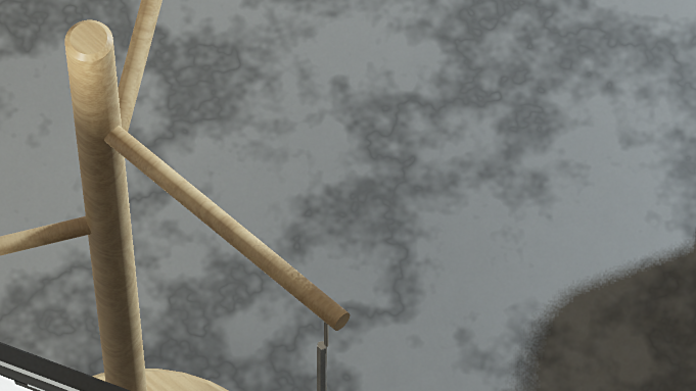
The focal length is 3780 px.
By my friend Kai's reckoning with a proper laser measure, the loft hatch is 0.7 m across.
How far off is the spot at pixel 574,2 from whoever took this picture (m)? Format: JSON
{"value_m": 1.91}

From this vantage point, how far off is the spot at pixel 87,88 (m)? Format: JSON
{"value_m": 1.39}

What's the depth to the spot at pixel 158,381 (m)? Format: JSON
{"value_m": 1.8}

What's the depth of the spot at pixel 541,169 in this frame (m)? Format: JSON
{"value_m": 1.87}

